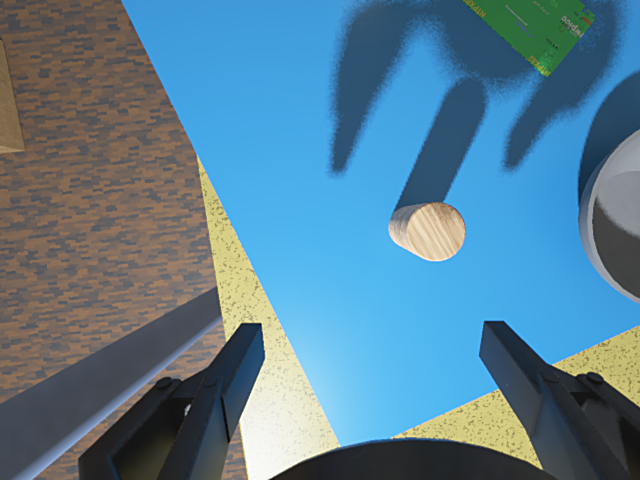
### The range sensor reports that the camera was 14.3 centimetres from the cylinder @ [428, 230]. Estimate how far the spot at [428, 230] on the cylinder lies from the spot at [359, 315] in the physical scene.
It comes to 10 centimetres.

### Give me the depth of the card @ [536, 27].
That's 18.7 centimetres.

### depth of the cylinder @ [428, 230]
Depth: 14.3 centimetres.

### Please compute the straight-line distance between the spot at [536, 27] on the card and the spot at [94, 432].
It comes to 171.8 centimetres.

